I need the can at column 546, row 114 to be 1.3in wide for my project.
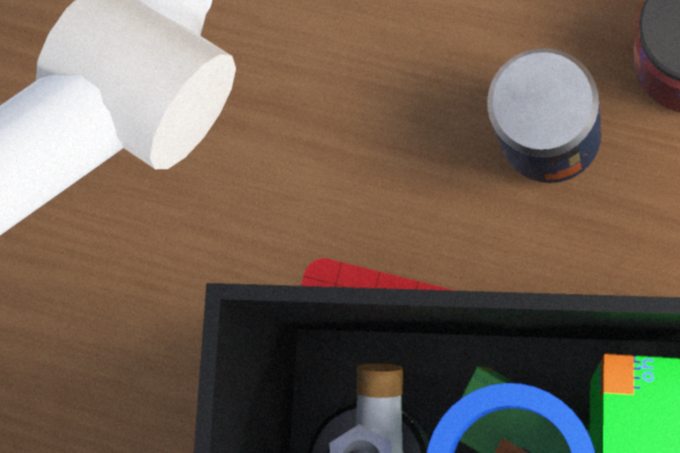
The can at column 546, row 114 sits 39.8in from the camera.
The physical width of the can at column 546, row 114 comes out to 2.8in.
